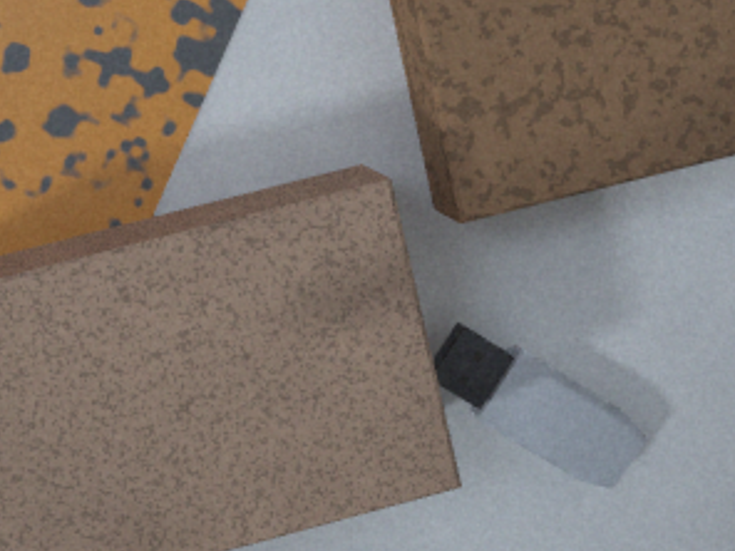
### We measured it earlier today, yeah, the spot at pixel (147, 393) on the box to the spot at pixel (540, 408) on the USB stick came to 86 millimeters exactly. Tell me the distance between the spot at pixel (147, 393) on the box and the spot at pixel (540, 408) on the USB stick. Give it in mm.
86

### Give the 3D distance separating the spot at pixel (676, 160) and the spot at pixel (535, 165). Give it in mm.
27

